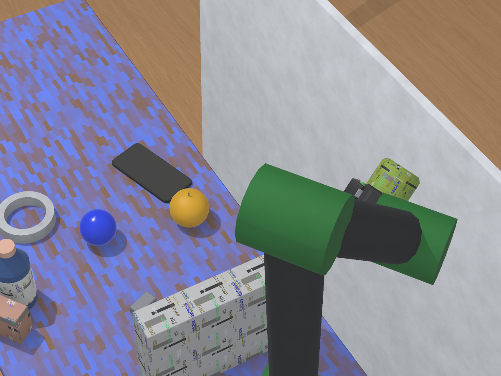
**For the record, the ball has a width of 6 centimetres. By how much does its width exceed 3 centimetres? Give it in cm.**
3

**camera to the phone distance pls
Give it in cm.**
167

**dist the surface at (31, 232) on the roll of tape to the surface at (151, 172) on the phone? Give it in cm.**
24

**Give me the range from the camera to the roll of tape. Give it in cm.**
156

